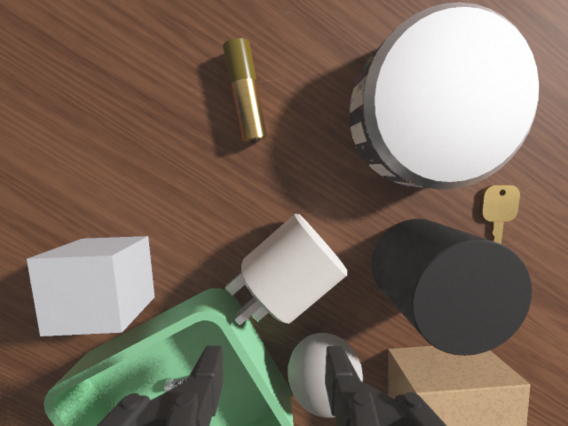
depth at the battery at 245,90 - 148 mm
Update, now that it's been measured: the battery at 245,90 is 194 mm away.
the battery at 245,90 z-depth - 194 mm
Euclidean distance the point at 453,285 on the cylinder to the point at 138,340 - 208 mm
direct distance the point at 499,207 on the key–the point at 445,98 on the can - 113 mm
